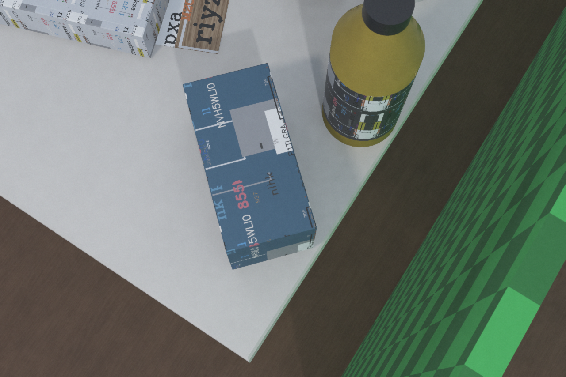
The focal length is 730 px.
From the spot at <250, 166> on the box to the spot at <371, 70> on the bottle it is 10.7 centimetres.
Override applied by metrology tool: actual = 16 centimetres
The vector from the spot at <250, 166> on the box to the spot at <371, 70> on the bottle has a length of 16 centimetres.
